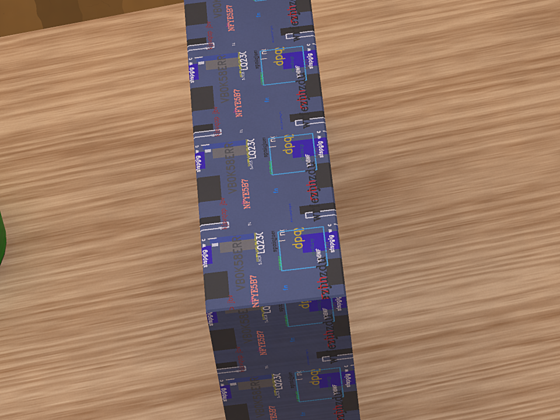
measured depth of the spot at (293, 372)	100.6 cm
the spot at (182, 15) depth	136.8 cm
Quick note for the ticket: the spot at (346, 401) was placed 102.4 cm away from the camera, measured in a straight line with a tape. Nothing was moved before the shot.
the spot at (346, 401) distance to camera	102.4 cm
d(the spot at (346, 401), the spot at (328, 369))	2.4 cm
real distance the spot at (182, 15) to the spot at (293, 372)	40.8 cm
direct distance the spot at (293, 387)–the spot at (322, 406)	2 cm
